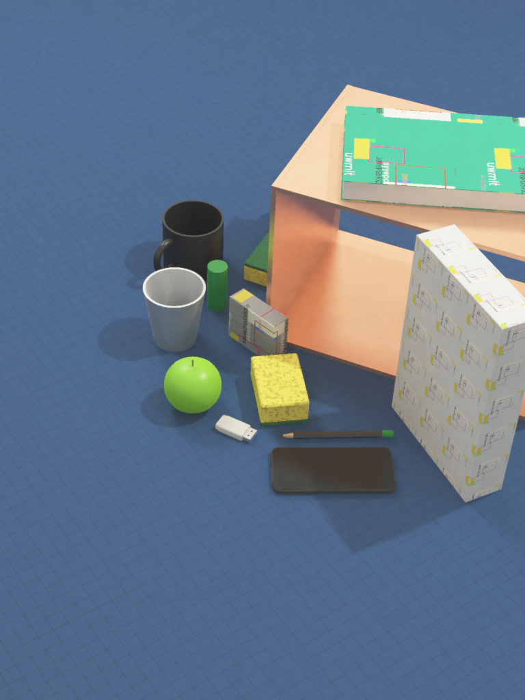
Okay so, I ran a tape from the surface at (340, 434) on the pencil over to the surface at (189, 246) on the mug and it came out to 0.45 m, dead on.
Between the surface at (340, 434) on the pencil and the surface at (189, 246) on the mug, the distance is 0.45 m.
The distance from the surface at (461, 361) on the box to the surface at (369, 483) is 0.25 m.
